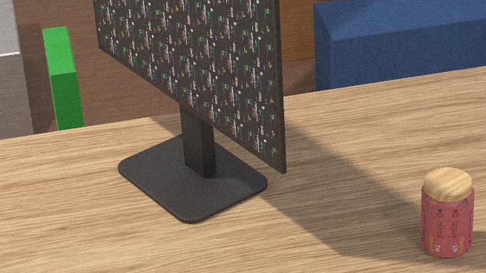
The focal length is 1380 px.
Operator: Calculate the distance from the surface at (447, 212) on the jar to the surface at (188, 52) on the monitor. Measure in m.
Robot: approximately 0.46 m
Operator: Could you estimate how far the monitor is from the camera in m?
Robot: approximately 2.09 m
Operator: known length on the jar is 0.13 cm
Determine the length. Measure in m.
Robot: Roughly 0.13 m. The 0.13 cm figure must have the wrong number or unit.
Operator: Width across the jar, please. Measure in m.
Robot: approximately 0.08 m
